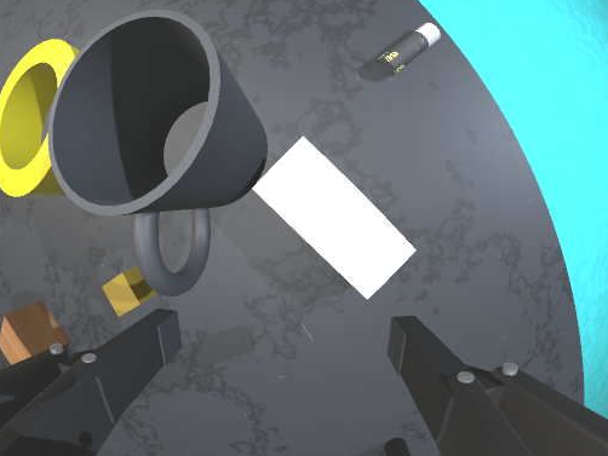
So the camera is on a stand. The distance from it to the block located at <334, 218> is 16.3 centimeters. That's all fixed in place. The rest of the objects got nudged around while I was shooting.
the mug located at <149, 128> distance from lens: 16.3 centimeters
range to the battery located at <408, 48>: 16.9 centimeters
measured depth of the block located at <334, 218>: 16.3 centimeters
